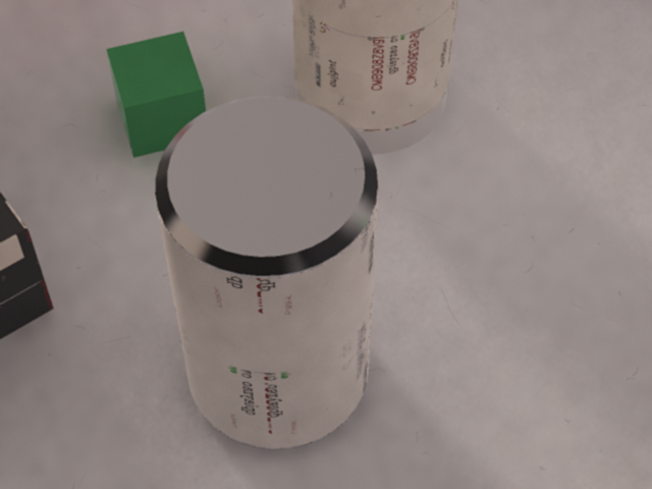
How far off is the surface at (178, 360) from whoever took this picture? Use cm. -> Roughly 50.7 cm from the viewpoint.
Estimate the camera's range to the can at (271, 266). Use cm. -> 38.7 cm from the camera.
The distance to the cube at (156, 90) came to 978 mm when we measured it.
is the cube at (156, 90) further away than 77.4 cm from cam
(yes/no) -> Yes
